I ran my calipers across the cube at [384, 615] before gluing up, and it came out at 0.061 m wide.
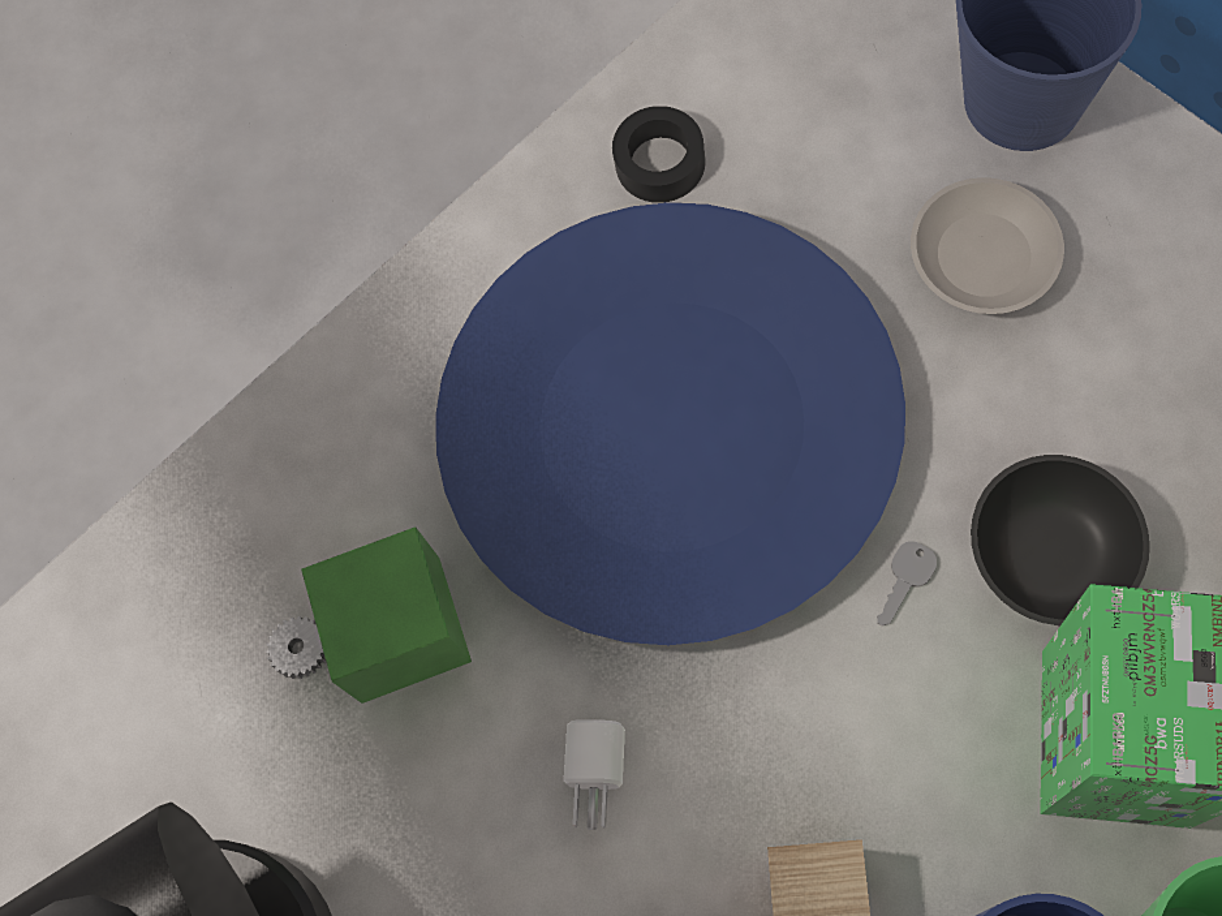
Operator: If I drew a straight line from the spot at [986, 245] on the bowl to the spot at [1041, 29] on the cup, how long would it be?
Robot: 0.128 m.
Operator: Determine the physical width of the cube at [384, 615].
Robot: 0.061 m.
